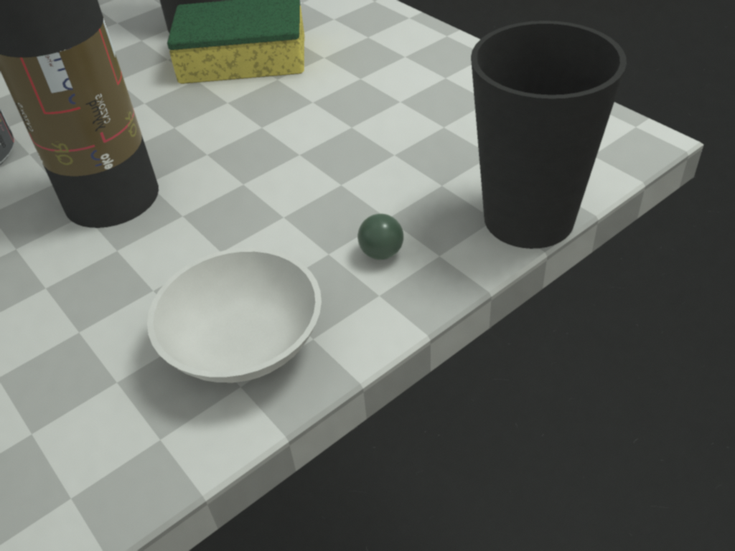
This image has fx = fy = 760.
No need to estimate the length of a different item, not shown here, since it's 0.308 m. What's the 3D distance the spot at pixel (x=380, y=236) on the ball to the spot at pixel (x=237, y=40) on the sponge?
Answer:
0.231 m
